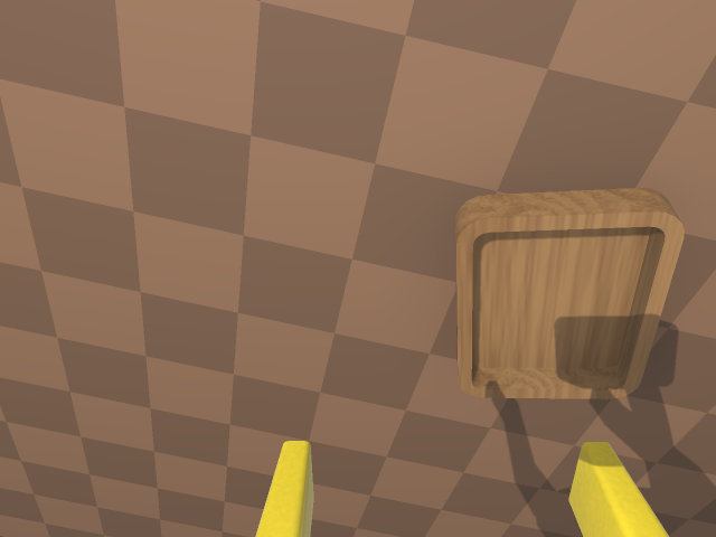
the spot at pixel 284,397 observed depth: 14 inches
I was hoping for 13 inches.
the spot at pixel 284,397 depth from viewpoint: 14 inches
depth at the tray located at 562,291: 10.7 inches
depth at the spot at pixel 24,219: 11.2 inches
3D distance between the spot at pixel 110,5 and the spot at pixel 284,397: 9.4 inches
